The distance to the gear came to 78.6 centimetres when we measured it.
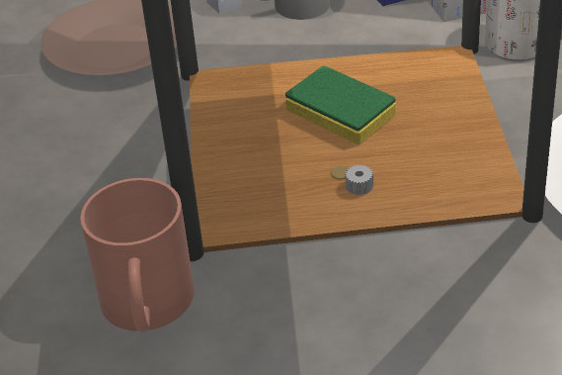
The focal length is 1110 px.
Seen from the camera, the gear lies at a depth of 78.6 centimetres.
